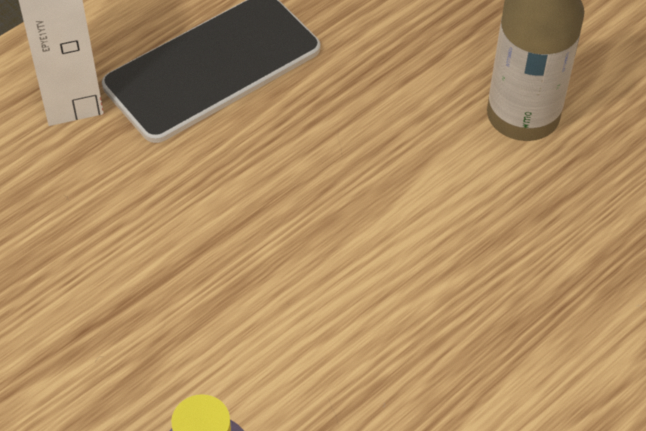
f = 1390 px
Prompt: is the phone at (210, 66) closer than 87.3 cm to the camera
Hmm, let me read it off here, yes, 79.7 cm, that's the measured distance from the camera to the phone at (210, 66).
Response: Yes

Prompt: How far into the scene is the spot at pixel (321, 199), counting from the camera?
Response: 75.1 cm

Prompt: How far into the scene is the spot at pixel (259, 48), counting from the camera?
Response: 80.5 cm

